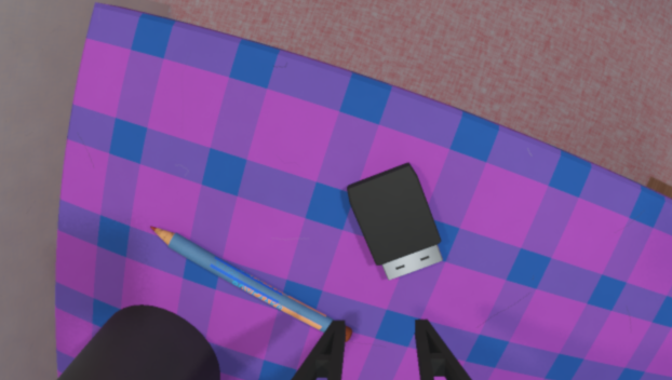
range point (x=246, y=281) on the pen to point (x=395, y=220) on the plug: 71 mm
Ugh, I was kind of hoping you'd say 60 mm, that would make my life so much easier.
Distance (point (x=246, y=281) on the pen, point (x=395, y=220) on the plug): 71 mm
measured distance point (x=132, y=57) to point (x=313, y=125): 86 mm
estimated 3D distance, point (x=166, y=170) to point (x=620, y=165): 1081 mm
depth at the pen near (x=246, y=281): 203 mm
